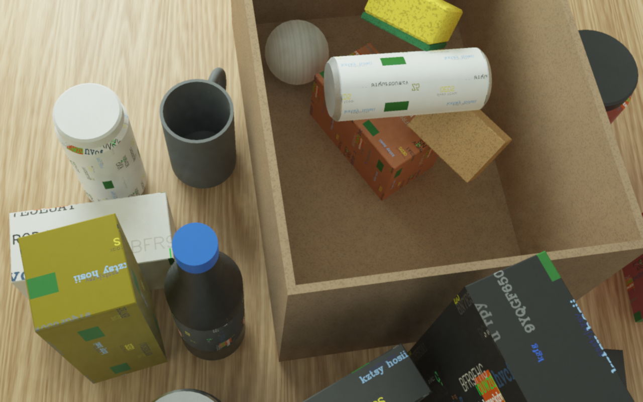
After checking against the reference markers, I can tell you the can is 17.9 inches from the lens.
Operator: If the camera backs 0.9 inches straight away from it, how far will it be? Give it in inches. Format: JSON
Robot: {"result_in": 18.8}
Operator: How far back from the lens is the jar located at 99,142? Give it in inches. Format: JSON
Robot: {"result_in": 18.2}
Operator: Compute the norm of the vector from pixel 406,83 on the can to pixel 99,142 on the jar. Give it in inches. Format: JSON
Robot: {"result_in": 7.4}
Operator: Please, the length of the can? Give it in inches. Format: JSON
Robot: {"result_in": 4}
